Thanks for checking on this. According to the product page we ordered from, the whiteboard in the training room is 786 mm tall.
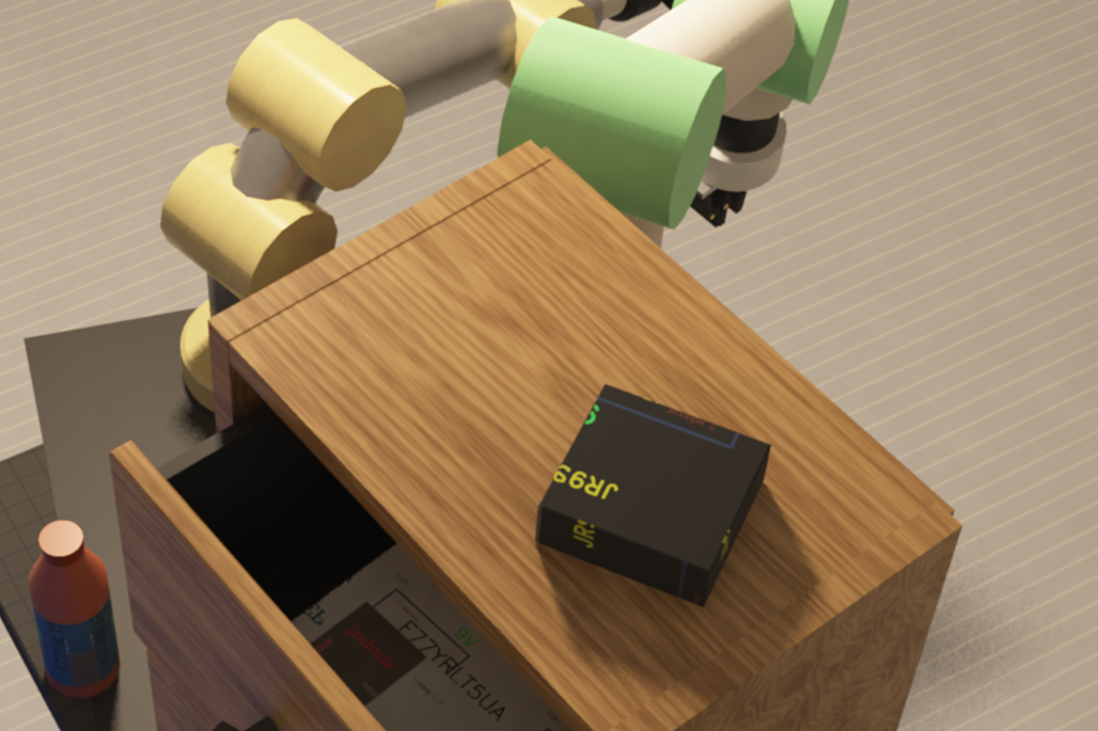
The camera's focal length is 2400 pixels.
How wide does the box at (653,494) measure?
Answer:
approx. 80 mm
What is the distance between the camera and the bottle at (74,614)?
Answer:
approx. 1682 mm
